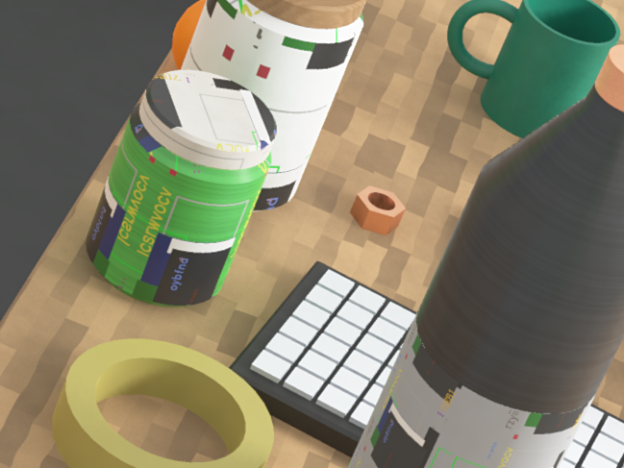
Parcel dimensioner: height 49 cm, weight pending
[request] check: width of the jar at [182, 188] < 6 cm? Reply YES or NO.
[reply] NO
